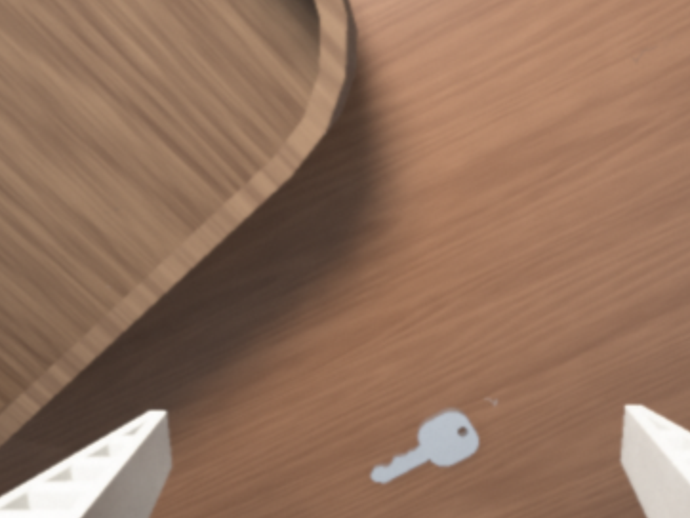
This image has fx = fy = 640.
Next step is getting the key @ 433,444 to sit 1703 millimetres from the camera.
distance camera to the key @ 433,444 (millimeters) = 231
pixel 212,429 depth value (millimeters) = 238
